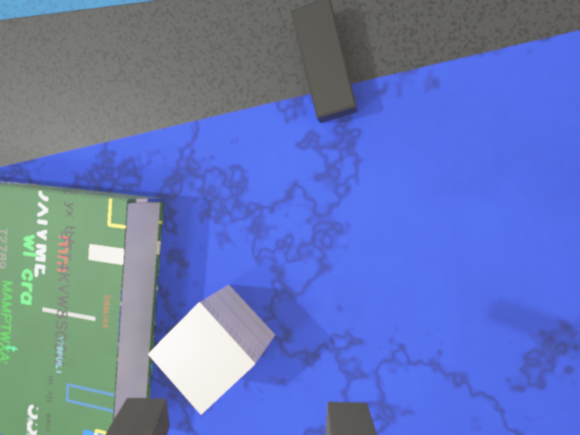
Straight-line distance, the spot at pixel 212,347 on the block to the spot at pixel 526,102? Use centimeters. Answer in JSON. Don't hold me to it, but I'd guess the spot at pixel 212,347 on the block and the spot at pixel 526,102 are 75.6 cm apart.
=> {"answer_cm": 19.1}
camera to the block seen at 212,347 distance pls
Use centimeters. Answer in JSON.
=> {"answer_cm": 18.5}
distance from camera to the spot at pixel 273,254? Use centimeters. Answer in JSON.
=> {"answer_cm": 21.7}
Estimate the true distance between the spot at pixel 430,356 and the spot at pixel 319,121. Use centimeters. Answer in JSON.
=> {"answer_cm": 13.6}
